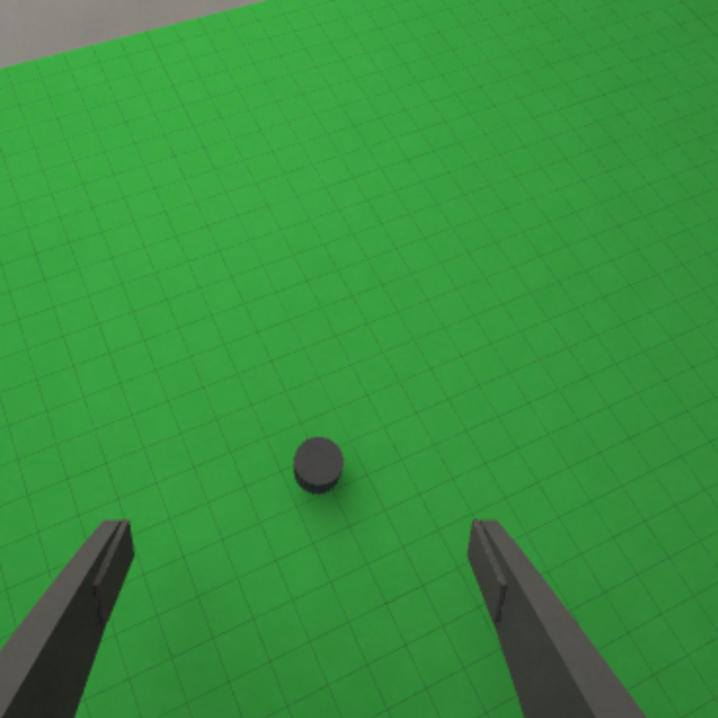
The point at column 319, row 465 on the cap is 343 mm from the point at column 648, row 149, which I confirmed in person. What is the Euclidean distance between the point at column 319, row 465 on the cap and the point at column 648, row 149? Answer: 343 mm
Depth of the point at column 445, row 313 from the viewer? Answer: about 366 mm
